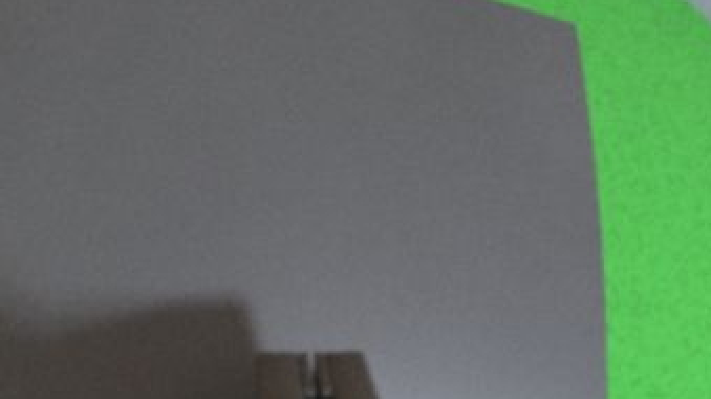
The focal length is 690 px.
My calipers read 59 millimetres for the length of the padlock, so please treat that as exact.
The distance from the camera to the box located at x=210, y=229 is 156 millimetres.
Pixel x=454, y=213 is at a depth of 178 millimetres.
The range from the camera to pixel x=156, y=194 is 155 millimetres.
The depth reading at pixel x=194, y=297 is 149 millimetres.
